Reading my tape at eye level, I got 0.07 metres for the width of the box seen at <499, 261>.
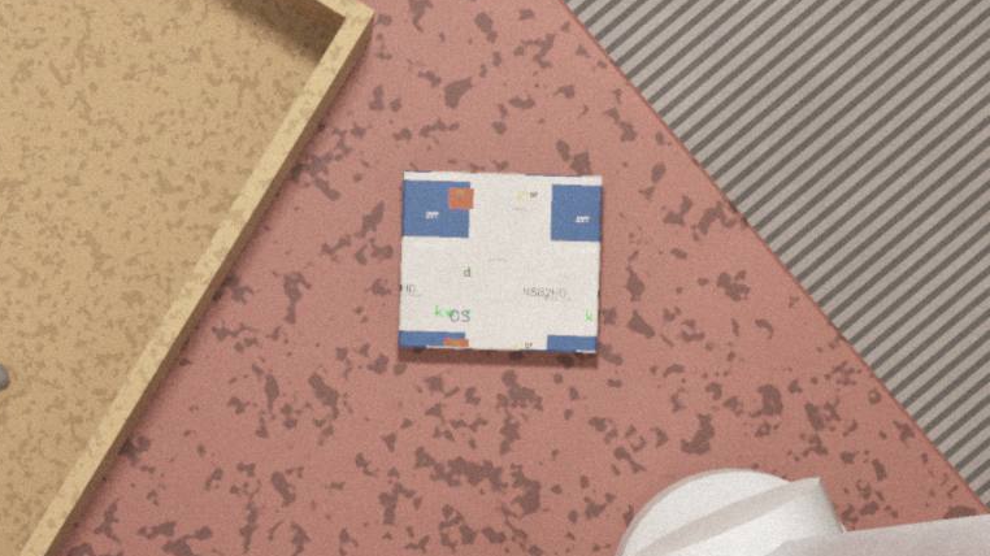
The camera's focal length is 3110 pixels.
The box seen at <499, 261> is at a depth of 1.09 metres.
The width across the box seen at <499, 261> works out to 0.07 metres.
